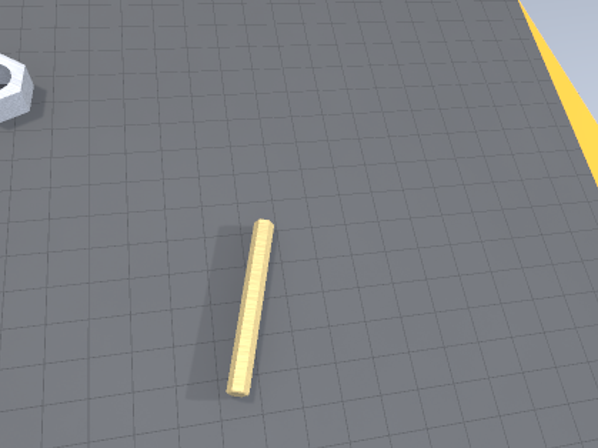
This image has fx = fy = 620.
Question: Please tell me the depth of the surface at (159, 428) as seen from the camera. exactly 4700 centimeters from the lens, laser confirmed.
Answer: About 22.6 centimeters, going by the photo. Is 4700 centimeters a typo?

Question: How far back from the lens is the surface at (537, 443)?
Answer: 23.3 centimeters

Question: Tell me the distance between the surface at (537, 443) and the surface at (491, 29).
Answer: 22.3 centimeters

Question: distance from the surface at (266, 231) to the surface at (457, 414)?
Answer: 10.6 centimeters

